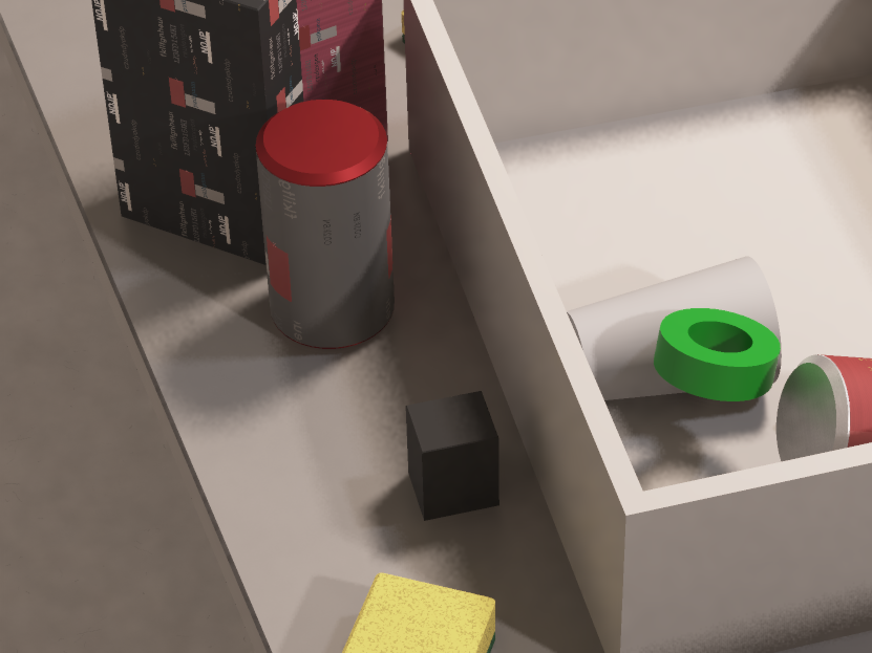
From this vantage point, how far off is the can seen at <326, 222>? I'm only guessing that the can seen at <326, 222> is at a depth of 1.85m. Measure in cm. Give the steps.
True size ≈ 13.2 cm
Endpoints: (319, 99), (330, 348)
Size in pixels = √((330 - 319)² + (348 - 99)²) = 249 px
Focal length ≈ 2610 px
Depth = focal length × true size / size in pixels = 2610 × 13.2 / 249 = 138.4 cm
